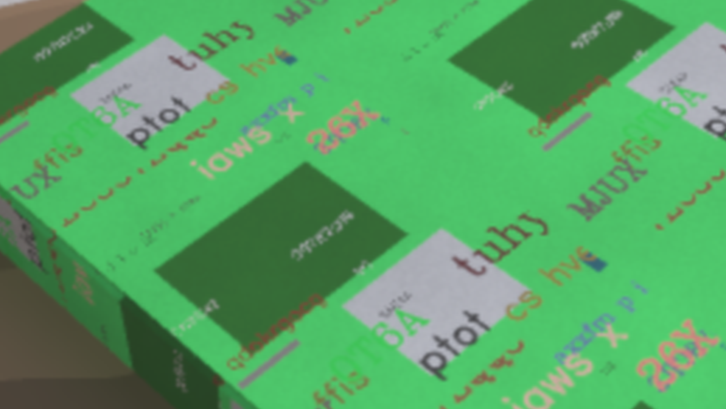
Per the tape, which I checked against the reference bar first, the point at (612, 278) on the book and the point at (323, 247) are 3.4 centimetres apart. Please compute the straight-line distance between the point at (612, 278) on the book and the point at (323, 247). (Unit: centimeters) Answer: 3.4 cm.
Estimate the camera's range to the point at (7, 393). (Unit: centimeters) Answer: 17.3 cm.
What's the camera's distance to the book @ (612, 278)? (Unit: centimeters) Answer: 16.7 cm.
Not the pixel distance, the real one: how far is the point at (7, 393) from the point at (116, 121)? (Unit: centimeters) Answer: 3.9 cm.
